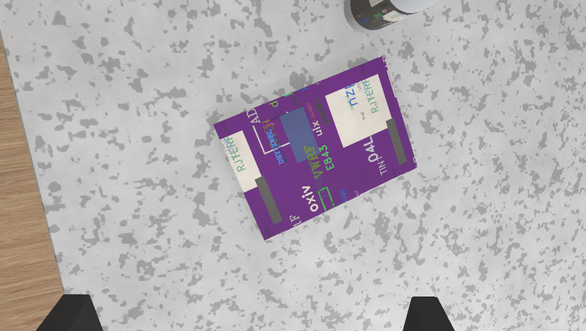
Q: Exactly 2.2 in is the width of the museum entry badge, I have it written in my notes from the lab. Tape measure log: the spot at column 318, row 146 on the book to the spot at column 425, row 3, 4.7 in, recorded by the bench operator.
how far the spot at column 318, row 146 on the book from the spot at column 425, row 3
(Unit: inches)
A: 4.7 in.
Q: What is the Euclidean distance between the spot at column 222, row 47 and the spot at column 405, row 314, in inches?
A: ~11.1 in.
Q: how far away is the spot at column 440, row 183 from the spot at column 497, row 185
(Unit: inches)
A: ~2.5 in.
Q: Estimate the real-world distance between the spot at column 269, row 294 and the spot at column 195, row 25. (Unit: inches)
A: ~8.4 in.
